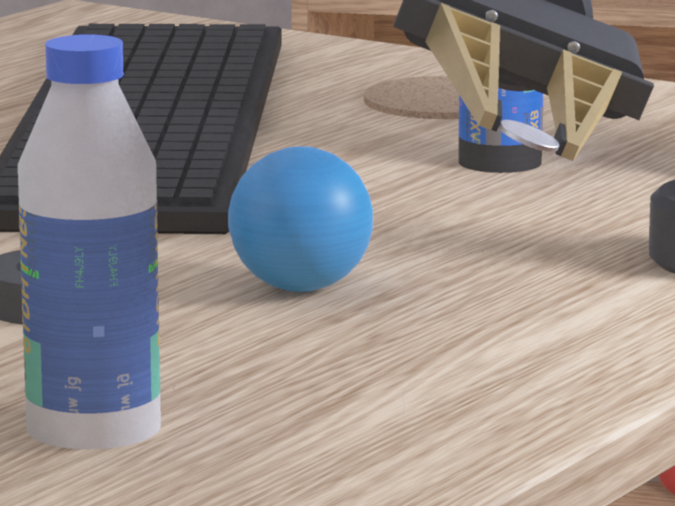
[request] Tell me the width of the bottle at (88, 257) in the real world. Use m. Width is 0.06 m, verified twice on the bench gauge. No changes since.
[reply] 0.06 m
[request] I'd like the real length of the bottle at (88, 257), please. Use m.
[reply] About 0.18 m
